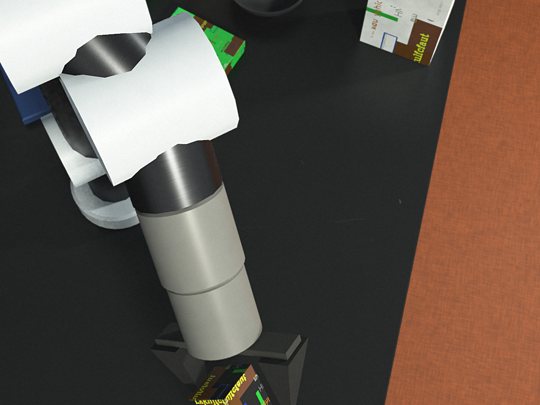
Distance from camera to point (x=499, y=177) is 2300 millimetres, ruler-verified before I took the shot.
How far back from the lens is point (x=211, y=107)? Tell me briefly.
The distance from the camera to point (x=211, y=107) is 615 millimetres.
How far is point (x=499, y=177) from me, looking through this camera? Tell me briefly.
Point (x=499, y=177) has a depth from the camera of 2300 millimetres.
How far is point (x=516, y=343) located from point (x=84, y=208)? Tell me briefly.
Measured point to point, point (x=516, y=343) and point (x=84, y=208) are 1370 millimetres apart.
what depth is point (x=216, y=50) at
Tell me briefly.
The distance between the lens and point (x=216, y=50) is 1315 millimetres.
